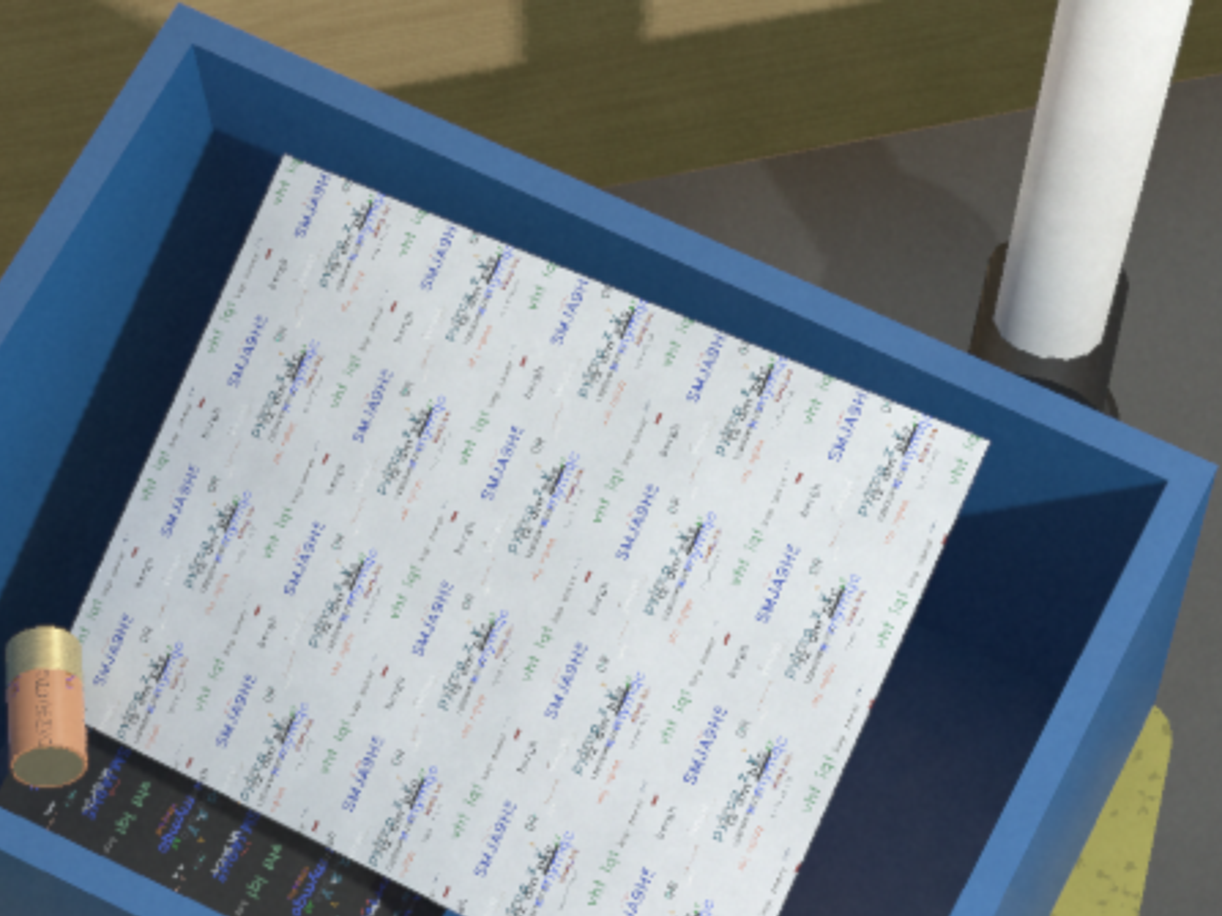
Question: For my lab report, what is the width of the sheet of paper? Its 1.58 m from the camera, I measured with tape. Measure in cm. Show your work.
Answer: Distance from the camera = 158.0 cm, as given
Edge pixels: (380, 871), (636, 299)
Size in the image = sqrt((636 - 380)^2 + (871 - 299)^2) = 627 px
Focal length: about 4010 px
Real size = distance from the camera * size in the image / focal length = 158.0 * 627 / 4010 = 24.7 cm
